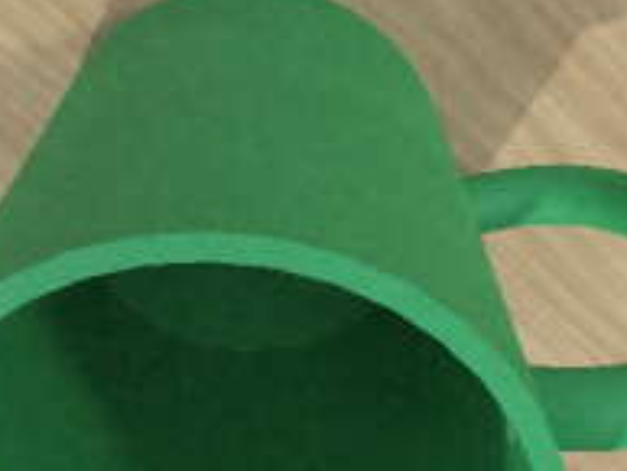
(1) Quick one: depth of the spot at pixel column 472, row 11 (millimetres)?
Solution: 210
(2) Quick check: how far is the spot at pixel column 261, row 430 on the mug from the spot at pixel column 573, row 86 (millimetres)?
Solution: 84
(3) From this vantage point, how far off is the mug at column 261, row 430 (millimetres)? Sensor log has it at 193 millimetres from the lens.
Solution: 193
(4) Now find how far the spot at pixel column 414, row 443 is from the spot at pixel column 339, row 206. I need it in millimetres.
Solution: 67
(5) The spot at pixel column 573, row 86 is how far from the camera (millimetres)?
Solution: 203
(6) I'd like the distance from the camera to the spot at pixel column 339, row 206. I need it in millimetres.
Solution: 111
